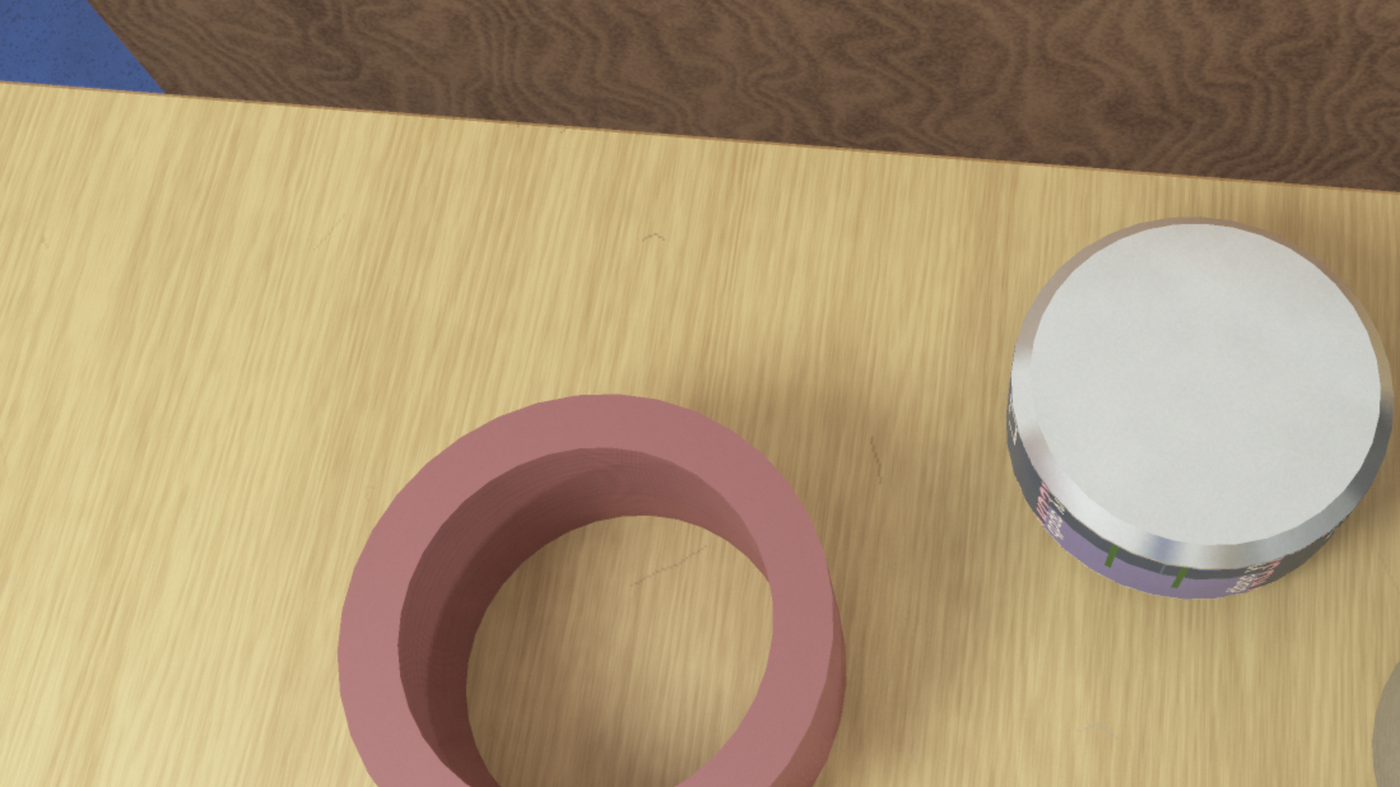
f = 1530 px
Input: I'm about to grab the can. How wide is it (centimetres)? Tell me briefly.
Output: Somewhere near 8.3 cm.
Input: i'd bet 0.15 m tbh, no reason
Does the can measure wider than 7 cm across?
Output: Yes.
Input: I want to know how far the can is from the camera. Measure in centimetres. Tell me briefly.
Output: Its depth is about 33.6 cm.
